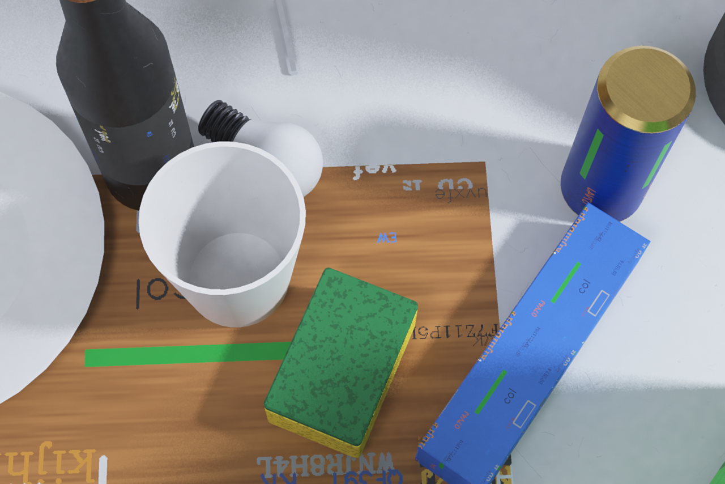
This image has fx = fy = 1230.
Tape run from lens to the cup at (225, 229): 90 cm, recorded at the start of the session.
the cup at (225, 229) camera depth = 90 cm.
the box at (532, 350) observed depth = 83 cm.
